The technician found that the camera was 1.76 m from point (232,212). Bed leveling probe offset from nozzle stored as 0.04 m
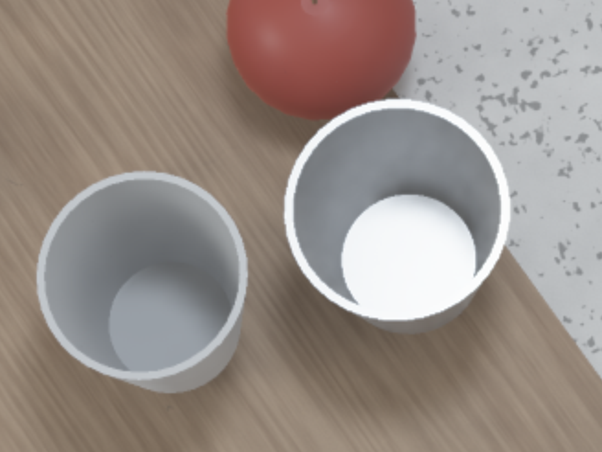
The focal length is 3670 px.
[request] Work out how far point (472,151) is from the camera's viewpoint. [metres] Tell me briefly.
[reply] The distance between the lens and point (472,151) is 1.65 m.
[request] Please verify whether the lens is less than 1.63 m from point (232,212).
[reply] No
